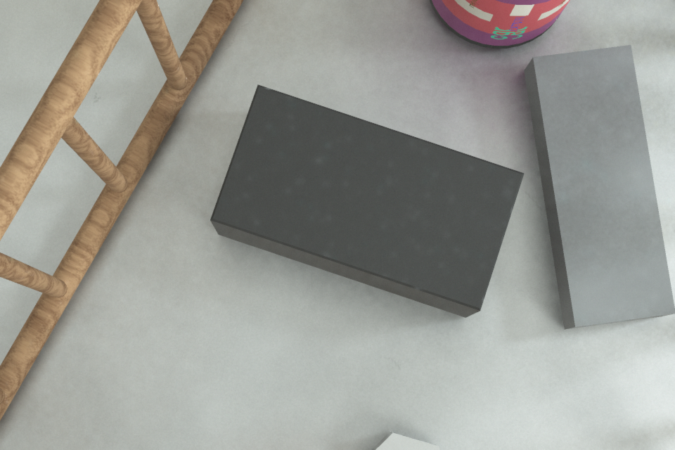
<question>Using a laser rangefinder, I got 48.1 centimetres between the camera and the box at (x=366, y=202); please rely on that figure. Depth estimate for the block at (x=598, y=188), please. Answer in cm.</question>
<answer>about 50.9 centimetres</answer>
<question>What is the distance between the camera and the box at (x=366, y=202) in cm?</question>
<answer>48.1 centimetres</answer>
